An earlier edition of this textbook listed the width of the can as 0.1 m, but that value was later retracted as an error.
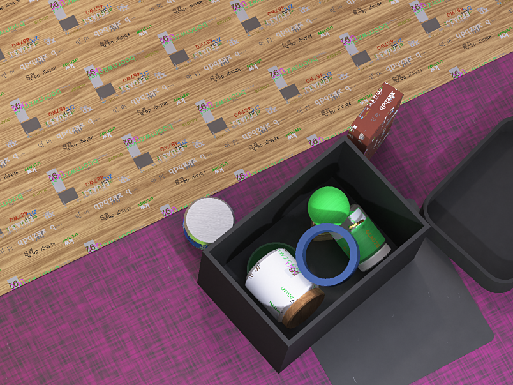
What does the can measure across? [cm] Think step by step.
Depth ≈ 306.4 cm
Edge pixels: (186, 236), (226, 203)
Apparent size = sqrt((226 - 186)^2 + (236 - 203)^2) = 52 px
Focal length ≈ 1880 px
Physical size = depth * apparent size / focal length = 306.4 * 52 / 1880 = 8.5 cm
